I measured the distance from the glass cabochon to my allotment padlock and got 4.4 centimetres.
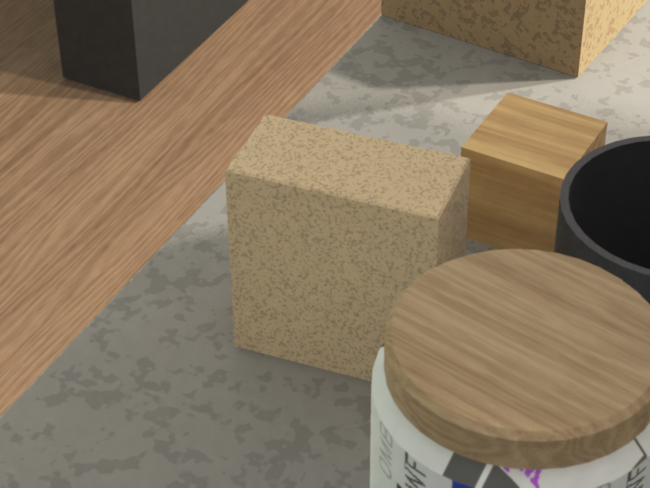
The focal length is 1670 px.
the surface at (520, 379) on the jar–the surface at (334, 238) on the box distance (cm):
14.4
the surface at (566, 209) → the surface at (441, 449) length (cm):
12.9
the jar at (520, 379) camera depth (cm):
46.9
